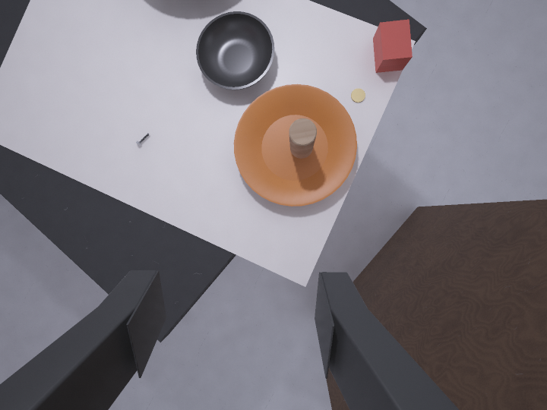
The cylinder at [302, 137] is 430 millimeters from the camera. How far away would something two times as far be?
That would be 860 millimeters.
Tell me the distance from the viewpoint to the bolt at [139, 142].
The depth is 553 millimeters.
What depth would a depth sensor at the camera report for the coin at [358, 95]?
The depth is 530 millimeters.
